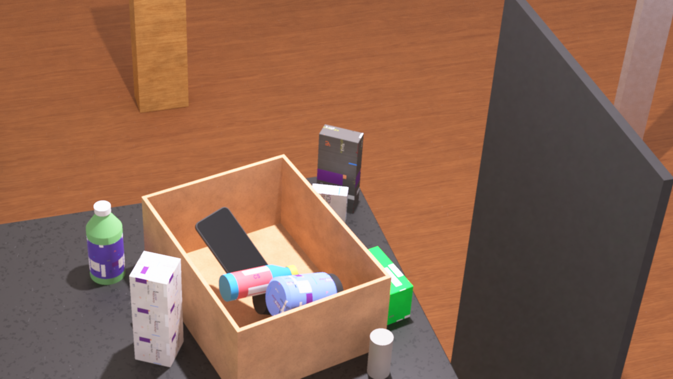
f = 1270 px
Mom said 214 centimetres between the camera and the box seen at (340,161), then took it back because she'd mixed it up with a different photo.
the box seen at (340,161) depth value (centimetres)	254
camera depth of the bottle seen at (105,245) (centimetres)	235
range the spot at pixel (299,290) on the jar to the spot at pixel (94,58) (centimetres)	251
